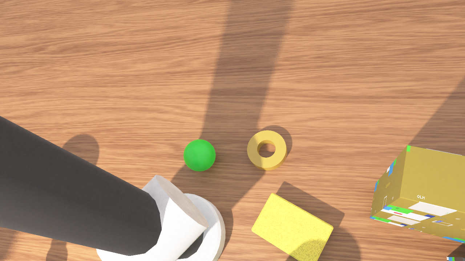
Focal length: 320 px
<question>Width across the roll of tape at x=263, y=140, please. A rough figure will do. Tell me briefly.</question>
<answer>About 7 centimetres across.</answer>
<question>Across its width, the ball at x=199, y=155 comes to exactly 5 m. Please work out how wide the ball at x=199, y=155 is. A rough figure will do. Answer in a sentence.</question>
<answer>About 5 centimetres, going by the photo. Is 5 m a typo?</answer>
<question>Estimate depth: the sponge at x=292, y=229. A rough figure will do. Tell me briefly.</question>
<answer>48 centimetres or so.</answer>
